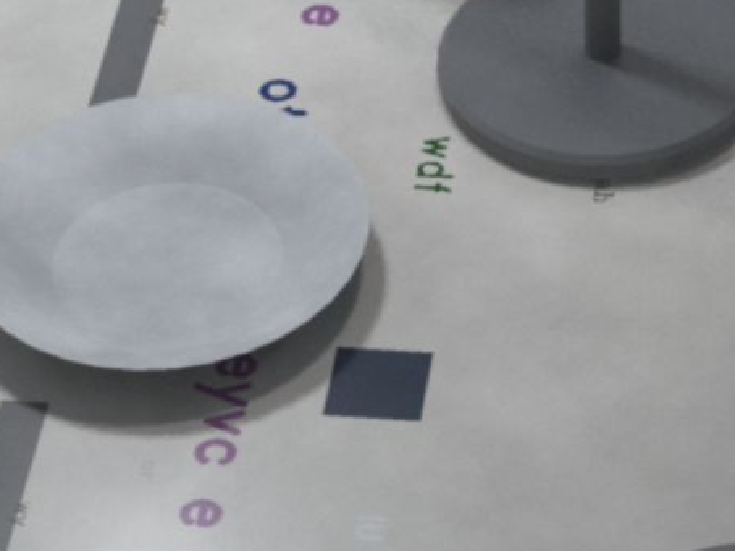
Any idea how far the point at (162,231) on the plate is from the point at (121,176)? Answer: It's about 0.04 m.
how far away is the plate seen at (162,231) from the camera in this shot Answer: Around 1.71 m.
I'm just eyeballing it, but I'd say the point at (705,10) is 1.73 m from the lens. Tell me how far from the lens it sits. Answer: That's 1.79 m.
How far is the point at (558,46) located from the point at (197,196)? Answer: I'd say 0.17 m.
